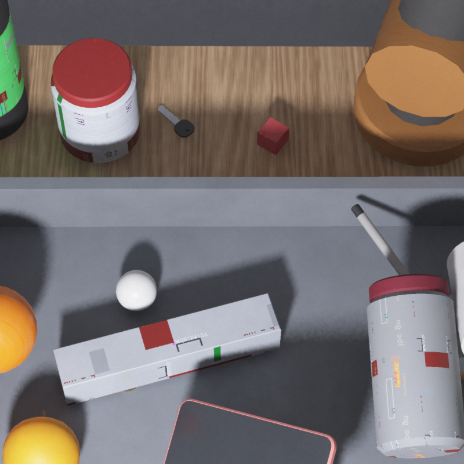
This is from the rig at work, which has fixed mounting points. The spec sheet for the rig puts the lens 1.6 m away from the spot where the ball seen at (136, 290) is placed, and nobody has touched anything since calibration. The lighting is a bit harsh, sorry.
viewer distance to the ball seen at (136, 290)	1.6 m
